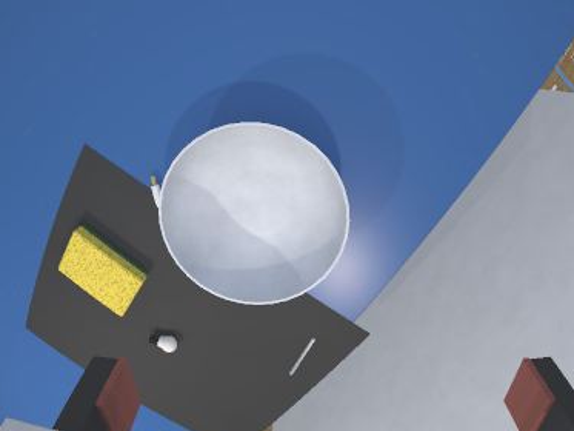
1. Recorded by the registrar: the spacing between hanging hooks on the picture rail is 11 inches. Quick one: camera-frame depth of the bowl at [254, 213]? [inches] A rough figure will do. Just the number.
17
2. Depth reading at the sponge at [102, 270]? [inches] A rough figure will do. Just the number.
18
